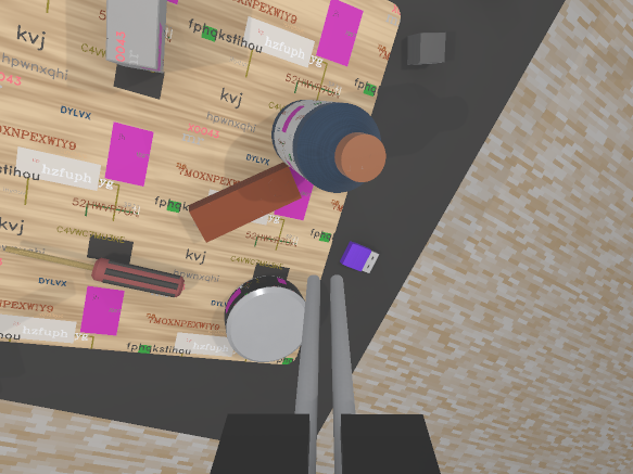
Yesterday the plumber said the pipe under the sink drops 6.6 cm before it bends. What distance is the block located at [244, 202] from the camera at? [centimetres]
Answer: 37.9 cm
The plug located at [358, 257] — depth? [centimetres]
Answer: 45 cm
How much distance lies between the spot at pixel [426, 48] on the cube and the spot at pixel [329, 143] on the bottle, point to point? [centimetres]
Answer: 17.6 cm
